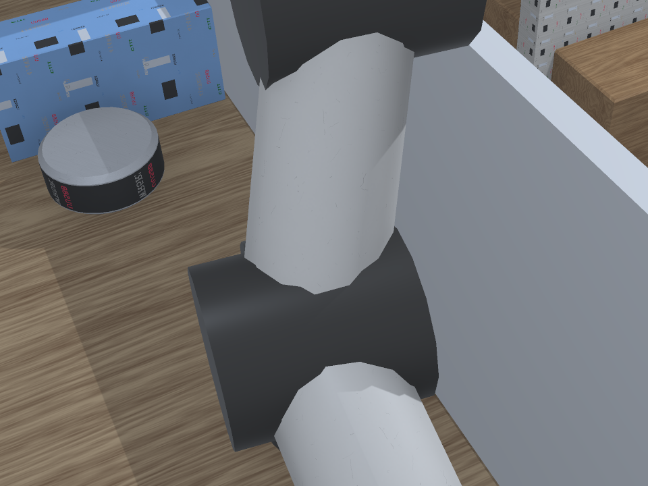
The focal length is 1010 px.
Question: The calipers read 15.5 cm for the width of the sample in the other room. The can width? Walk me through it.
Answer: Depth ≈ 70.4 cm
Edge pixels: (42, 173), (161, 147)
Size in pixels = sqrt((161 - 42)^2 + (173 - 147)^2) = 122 px
Physical size = depth * size in pixels / focal length = 70.4 * 122 / 1010 = 8.5 cm
